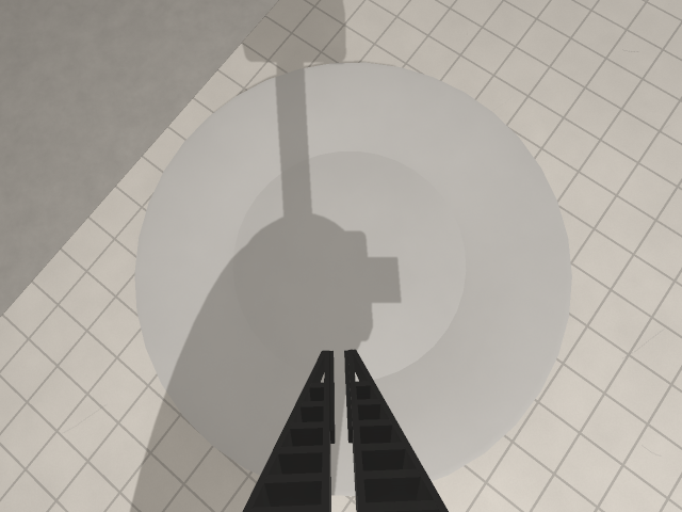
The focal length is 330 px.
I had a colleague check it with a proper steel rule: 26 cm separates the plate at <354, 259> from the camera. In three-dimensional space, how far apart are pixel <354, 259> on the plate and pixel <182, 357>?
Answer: about 14.7 cm
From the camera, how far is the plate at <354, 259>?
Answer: 26 cm
